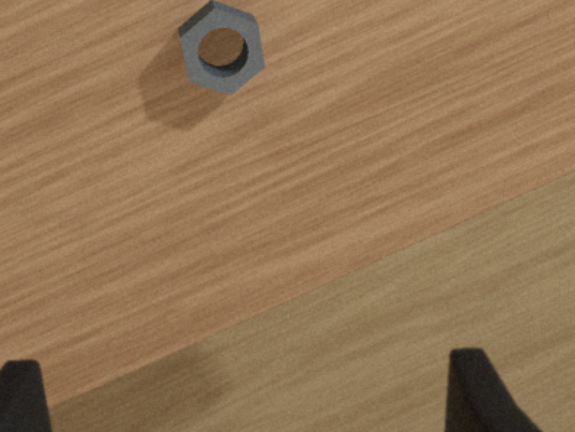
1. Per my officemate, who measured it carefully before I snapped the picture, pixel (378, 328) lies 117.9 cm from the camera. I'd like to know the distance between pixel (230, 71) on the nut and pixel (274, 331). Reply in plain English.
I get 81.9 cm.
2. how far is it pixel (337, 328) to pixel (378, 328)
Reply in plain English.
I get 6.4 cm.
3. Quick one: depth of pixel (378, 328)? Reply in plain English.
The camera is 117.9 cm from pixel (378, 328).
